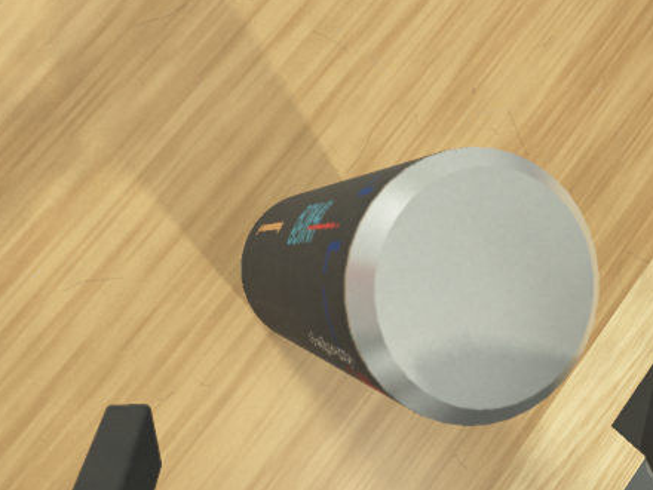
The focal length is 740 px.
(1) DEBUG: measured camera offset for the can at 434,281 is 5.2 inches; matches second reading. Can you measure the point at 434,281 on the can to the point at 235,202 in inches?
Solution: approx. 5.4 inches
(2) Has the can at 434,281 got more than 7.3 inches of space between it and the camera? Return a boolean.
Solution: false
